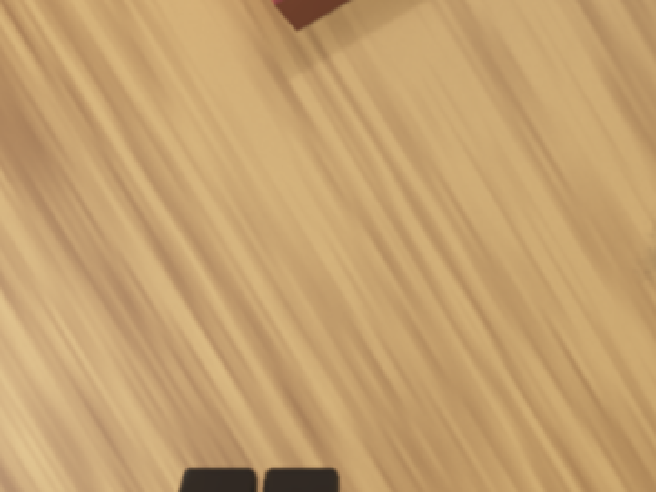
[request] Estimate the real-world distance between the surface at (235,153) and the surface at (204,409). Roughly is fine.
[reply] roughly 6cm
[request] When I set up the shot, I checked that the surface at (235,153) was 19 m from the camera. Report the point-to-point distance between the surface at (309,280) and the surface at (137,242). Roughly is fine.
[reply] roughly 4cm
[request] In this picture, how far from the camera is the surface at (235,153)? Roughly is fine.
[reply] About 19cm, going by the photo. Is 19 m a typo?
